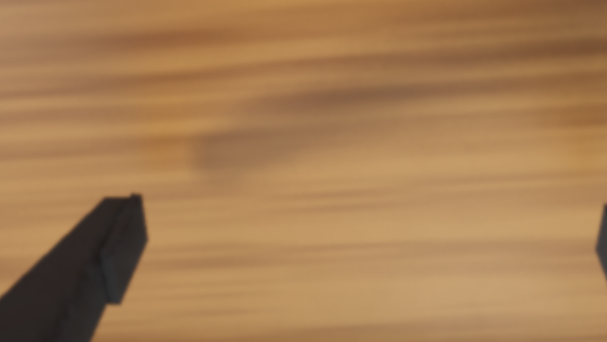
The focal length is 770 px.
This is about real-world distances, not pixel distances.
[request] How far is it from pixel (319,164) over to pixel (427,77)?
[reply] 2.4 centimetres
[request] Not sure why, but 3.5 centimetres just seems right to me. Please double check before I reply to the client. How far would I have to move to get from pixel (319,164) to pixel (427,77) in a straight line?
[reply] 2.4 centimetres
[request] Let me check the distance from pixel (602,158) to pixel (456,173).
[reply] 2.5 centimetres
